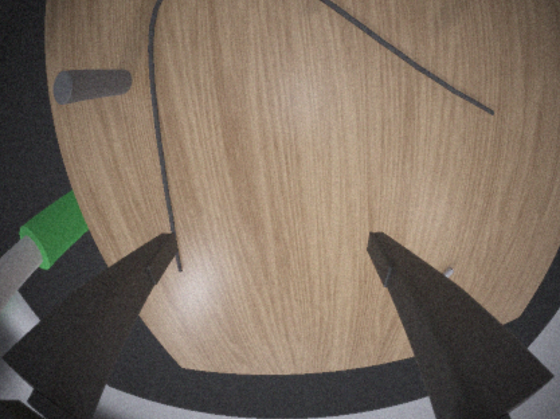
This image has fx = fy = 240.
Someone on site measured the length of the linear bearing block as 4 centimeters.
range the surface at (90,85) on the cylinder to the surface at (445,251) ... 39 centimeters.
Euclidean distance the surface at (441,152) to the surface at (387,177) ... 6 centimeters.
